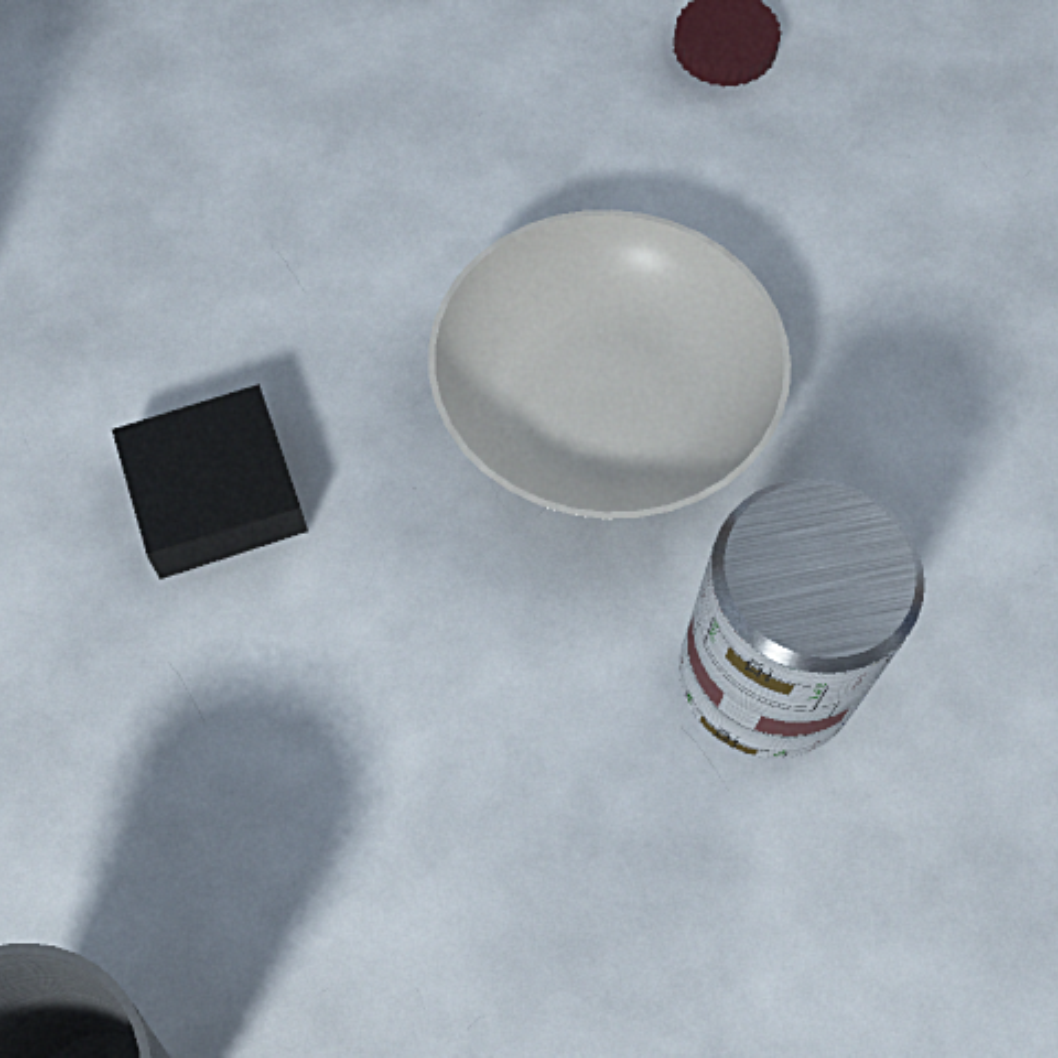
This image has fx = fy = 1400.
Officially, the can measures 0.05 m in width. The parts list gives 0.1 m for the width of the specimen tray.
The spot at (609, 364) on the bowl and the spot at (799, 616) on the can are 0.15 m apart.
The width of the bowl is 0.12 m.
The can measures 0.05 m across.
